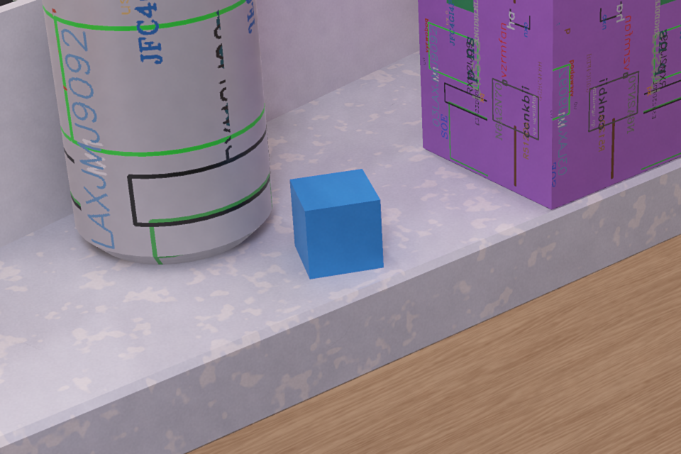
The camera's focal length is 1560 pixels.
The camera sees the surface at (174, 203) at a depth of 46.9cm.
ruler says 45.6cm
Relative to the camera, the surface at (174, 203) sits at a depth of 45.6cm.
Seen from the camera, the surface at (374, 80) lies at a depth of 59.5cm.
